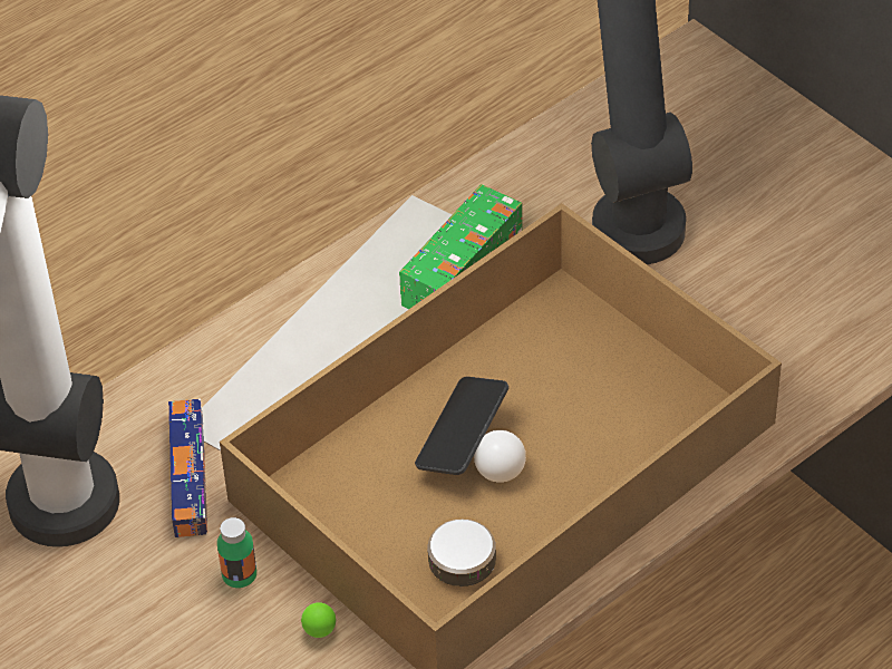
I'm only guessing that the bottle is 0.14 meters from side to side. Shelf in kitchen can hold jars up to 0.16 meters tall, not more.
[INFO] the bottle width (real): 0.04 meters
